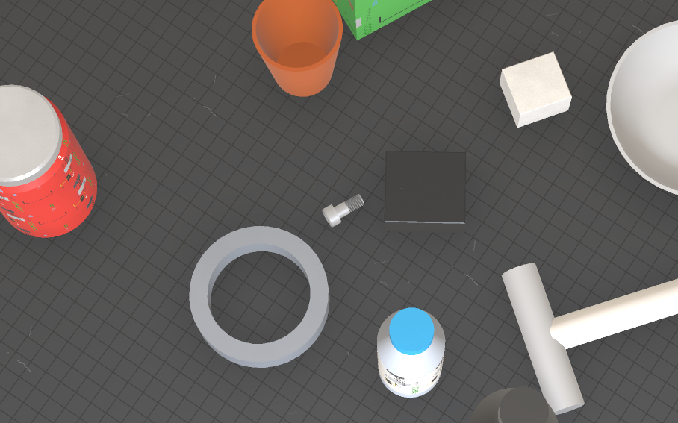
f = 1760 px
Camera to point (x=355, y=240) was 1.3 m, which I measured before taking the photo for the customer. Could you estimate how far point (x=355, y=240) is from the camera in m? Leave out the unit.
1.3
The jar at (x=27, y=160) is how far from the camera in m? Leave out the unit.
1.17
